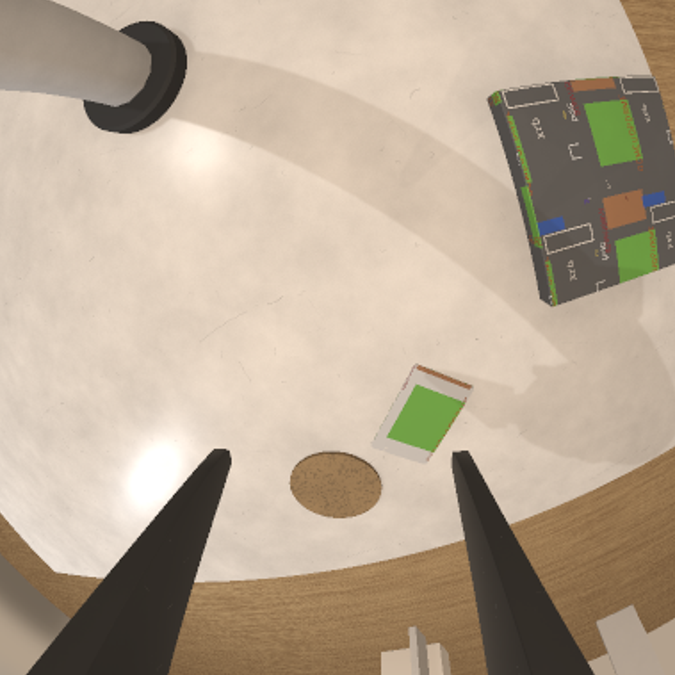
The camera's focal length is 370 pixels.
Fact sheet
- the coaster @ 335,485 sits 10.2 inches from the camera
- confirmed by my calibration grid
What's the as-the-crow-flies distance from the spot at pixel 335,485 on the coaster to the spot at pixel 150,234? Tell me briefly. Straight line: 8.5 inches.
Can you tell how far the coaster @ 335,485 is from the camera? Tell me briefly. 10.2 inches.
